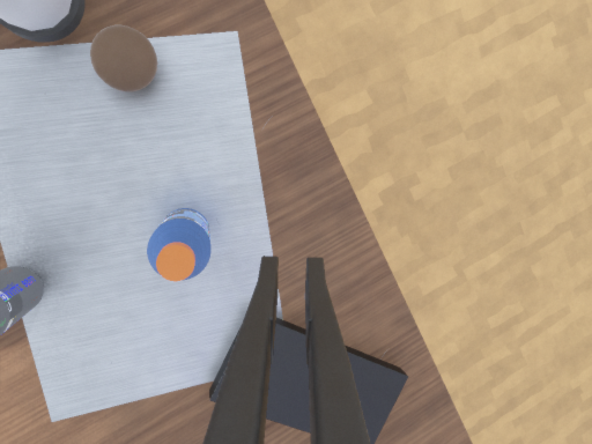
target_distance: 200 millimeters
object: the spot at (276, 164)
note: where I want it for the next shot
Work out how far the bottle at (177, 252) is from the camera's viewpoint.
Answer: 312 millimeters
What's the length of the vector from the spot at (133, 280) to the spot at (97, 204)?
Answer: 97 millimeters
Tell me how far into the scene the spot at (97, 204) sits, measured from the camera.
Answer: 438 millimeters
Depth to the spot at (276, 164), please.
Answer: 478 millimeters
